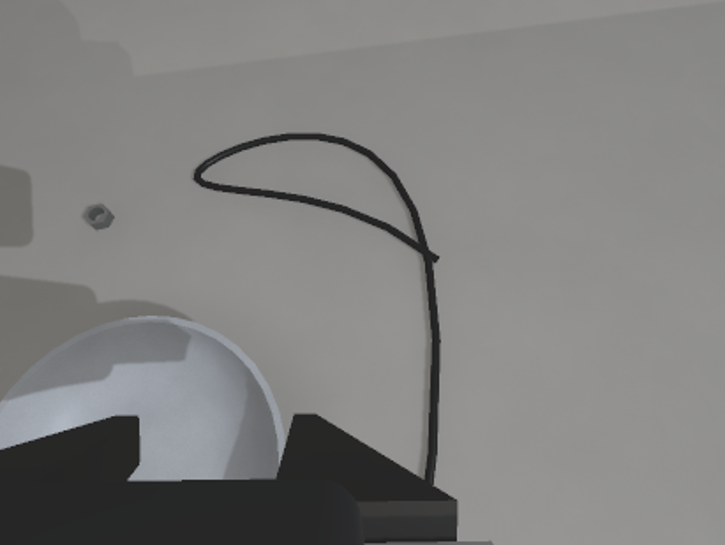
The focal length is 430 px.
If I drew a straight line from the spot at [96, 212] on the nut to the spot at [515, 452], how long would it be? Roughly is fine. 26 centimetres
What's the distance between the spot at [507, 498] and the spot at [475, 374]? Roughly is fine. 6 centimetres
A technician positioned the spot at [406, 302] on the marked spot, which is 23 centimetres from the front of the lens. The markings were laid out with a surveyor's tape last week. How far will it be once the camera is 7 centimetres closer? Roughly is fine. 16 centimetres
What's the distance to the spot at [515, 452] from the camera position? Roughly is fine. 20 centimetres
